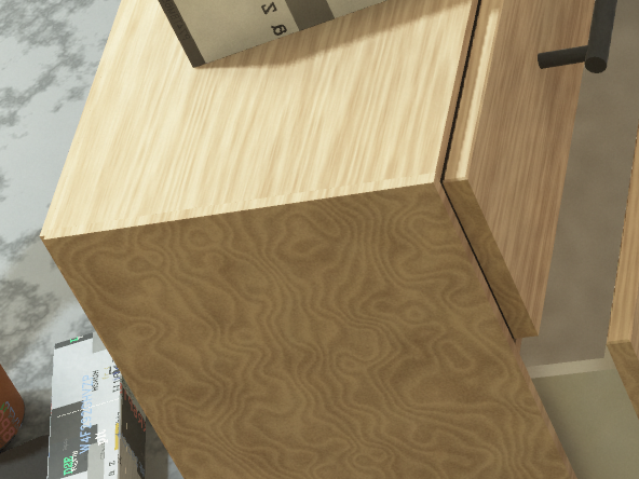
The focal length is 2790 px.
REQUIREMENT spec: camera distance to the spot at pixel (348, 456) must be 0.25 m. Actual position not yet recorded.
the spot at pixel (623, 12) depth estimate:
1.67 m
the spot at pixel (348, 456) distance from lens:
1.41 m
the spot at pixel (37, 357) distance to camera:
1.85 m
